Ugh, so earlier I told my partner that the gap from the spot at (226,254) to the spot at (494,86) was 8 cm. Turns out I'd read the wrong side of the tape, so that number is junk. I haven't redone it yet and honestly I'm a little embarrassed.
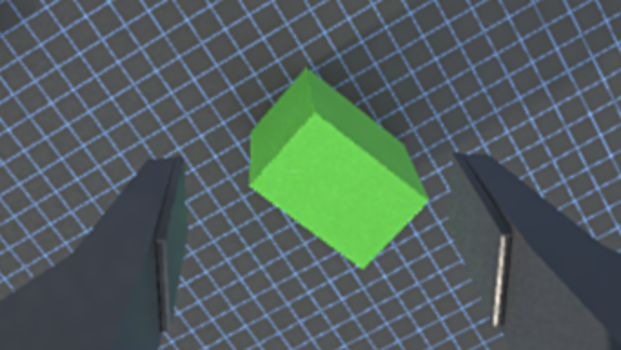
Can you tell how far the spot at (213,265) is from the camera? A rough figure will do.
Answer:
29 cm
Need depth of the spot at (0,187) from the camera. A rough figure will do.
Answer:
27 cm
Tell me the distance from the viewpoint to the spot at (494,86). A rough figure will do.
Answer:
27 cm
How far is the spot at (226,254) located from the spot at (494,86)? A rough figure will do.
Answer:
11 cm
